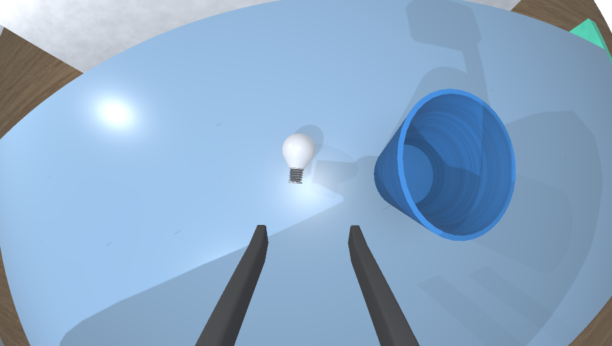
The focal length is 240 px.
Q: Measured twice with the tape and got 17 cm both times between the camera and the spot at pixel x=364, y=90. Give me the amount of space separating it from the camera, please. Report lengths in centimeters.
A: 17 centimeters.
